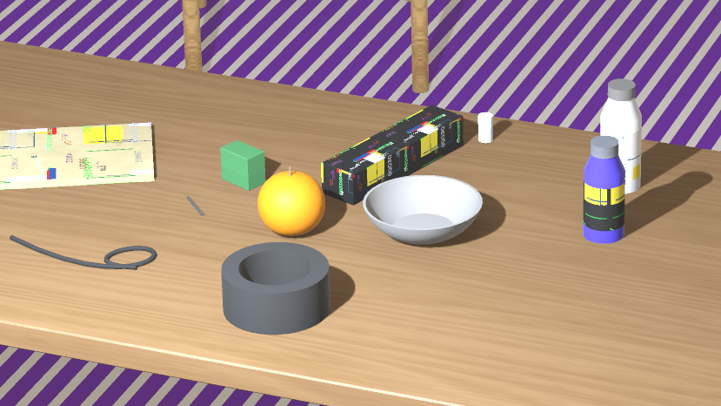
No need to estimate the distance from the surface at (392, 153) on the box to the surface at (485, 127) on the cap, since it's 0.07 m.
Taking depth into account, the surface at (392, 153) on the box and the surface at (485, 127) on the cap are 0.07 m apart.
